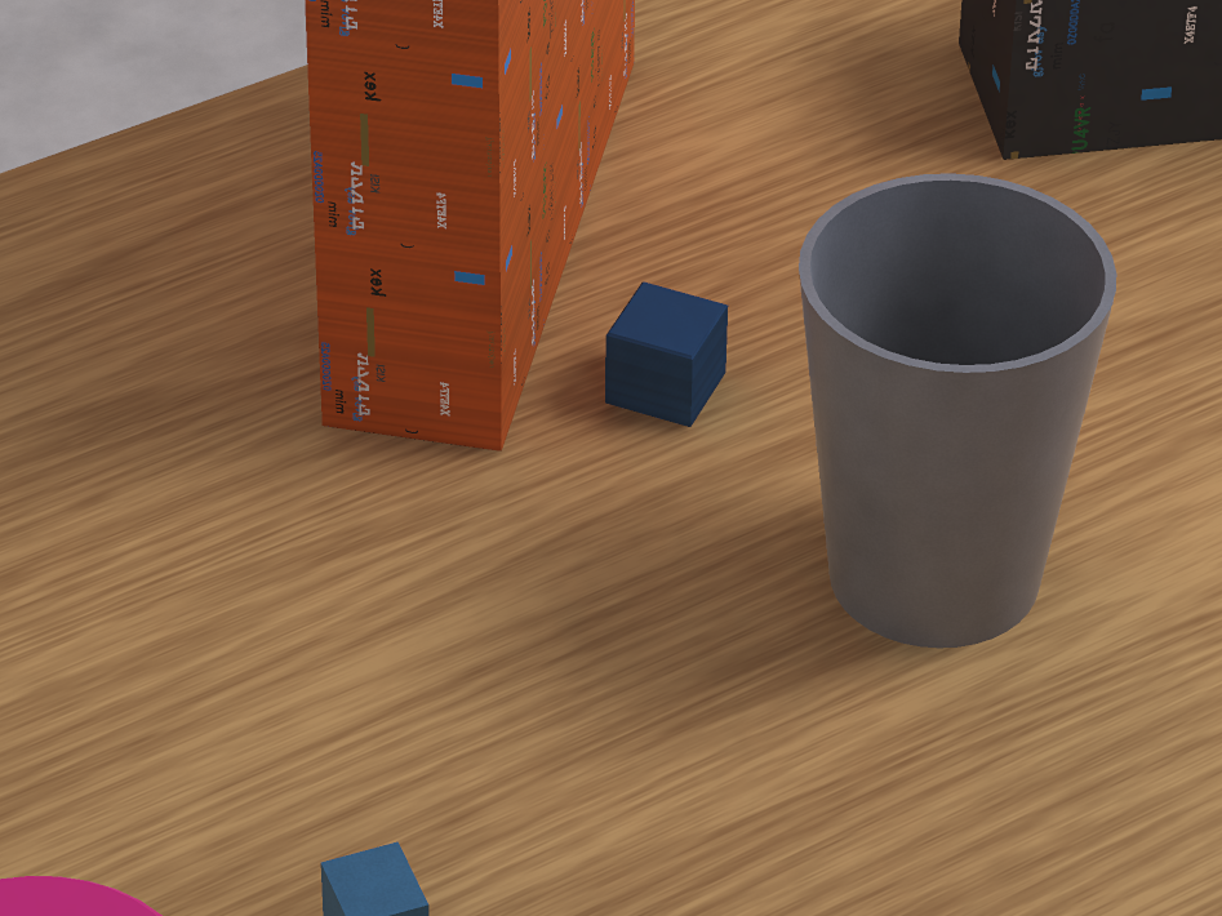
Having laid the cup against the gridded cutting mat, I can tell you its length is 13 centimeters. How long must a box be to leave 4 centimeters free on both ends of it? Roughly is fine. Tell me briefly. It works out to 21 centimeters.
